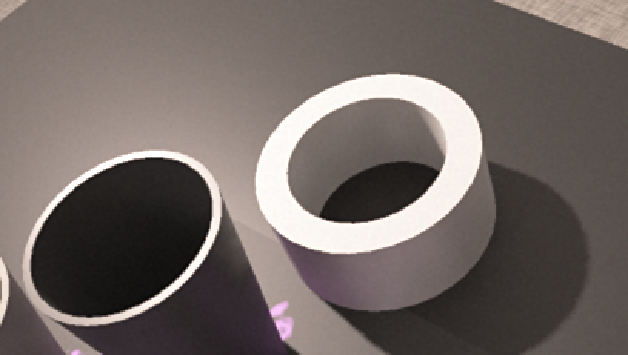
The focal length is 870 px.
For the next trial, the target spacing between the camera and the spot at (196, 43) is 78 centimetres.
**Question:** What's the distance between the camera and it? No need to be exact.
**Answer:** Approx. 58 centimetres.

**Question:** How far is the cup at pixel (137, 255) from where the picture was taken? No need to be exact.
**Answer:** Approx. 38 centimetres.

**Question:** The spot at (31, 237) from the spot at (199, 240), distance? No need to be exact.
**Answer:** Approx. 7 centimetres.

